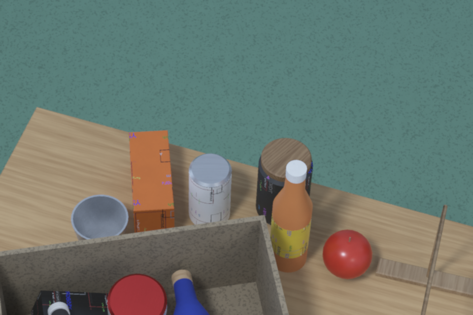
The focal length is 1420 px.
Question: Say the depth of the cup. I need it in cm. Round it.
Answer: 224 centimetres

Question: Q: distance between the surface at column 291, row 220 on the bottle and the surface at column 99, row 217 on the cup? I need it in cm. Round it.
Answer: 32 centimetres

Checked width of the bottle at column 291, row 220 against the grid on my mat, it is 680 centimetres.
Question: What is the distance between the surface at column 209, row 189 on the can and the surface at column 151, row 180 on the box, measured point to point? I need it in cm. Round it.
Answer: 10 centimetres

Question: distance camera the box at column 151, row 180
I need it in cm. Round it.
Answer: 222 centimetres

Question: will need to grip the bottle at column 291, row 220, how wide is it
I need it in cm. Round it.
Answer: I think there's been a mix-up: it looks like 6 centimetres, not 680 centimetres.

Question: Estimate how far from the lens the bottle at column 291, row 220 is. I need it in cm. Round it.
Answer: 211 centimetres

